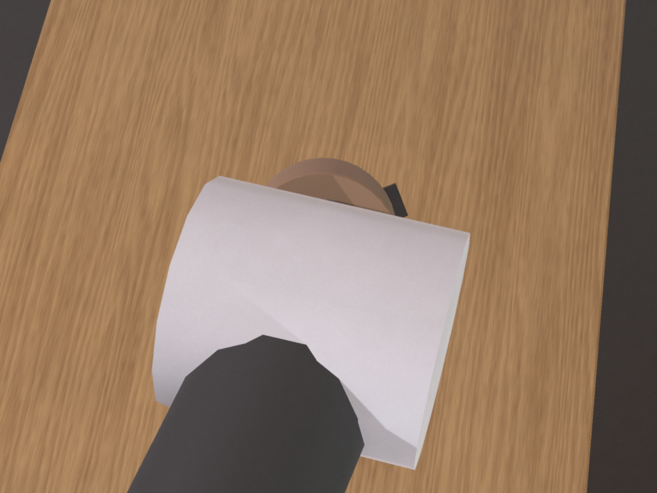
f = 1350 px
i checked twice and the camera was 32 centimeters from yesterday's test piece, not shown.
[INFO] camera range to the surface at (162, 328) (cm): 50
